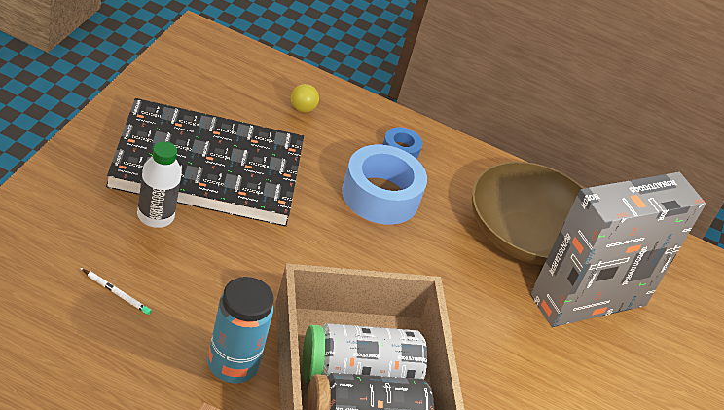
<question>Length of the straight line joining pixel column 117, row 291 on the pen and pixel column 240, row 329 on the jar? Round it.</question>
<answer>0.2 m.</answer>
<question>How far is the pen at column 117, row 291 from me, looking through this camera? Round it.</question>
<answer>1.5 m.</answer>
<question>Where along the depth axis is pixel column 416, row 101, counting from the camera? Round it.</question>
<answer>2.8 m.</answer>
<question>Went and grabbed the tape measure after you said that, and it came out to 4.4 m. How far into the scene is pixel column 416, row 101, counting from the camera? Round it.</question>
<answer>4.4 m.</answer>
